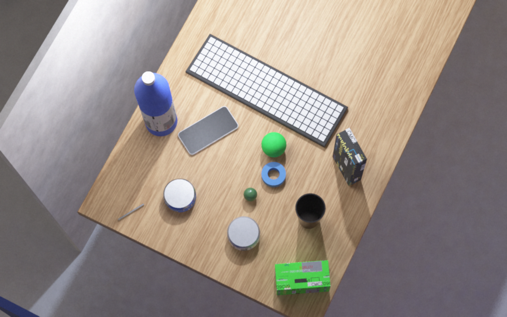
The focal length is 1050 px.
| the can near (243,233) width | 0.08 m |
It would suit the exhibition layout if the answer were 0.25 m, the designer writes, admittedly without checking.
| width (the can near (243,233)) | 0.08 m |
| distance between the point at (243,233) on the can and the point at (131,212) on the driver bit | 0.3 m |
